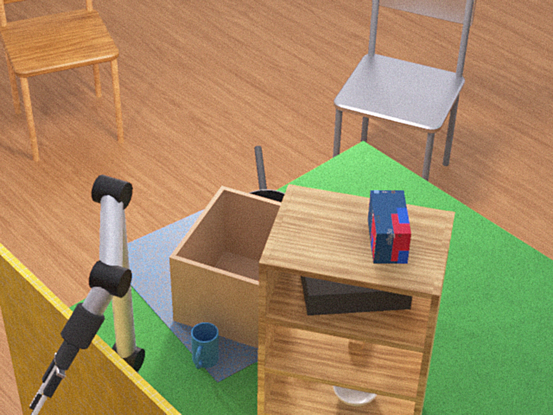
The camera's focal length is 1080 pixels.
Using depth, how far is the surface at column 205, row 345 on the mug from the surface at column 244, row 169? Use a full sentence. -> The straight-line distance between the surface at column 205, row 345 on the mug and the surface at column 244, row 169 is 2.14 m.
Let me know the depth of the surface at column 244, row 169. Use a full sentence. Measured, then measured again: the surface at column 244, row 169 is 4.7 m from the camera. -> The surface at column 244, row 169 has a depth from the camera of 4.7 m.
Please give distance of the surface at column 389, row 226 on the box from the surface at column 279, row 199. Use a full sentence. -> The direct distance between the surface at column 389, row 226 on the box and the surface at column 279, row 199 works out to 1.03 m.
